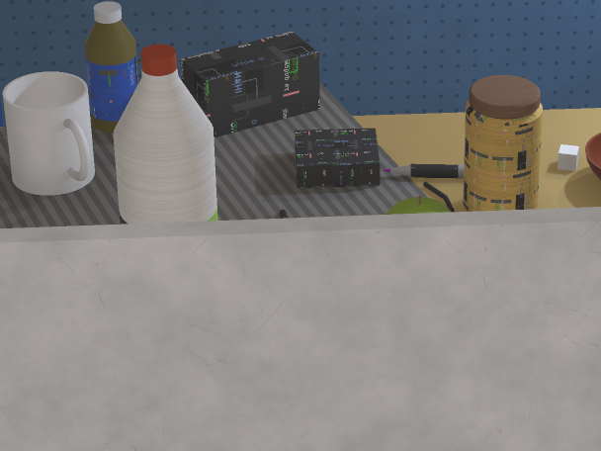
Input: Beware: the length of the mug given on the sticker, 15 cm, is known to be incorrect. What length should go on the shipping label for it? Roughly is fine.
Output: around 13 cm
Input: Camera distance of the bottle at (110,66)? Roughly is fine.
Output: around 214 cm
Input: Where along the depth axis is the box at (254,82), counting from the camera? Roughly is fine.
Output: around 217 cm
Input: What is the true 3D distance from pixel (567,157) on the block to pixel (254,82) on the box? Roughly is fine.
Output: around 36 cm
